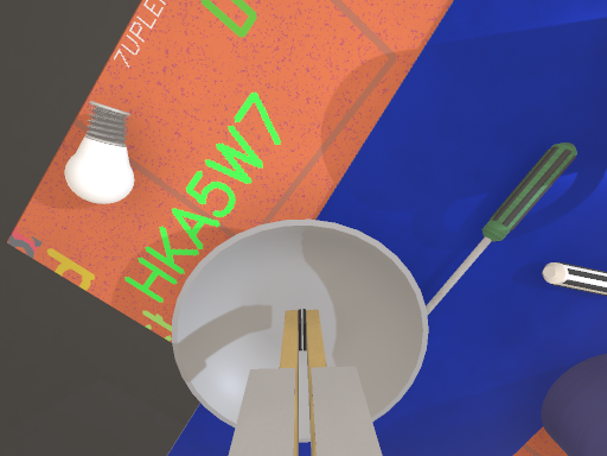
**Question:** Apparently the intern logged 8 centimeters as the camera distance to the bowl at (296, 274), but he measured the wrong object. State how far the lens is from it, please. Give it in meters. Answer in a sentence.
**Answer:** The depth at the bowl at (296, 274) is 0.158 metres.

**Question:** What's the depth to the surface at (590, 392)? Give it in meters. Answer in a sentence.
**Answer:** The depth at the surface at (590, 392) is 0.169 metres.

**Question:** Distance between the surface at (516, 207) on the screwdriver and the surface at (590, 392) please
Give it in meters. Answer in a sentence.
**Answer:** The vector from the surface at (516, 207) on the screwdriver to the surface at (590, 392) has a length of 0.143 metres.

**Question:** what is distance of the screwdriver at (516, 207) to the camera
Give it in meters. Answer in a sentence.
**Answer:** The distance from the camera to the screwdriver at (516, 207) is 0.144 metres.

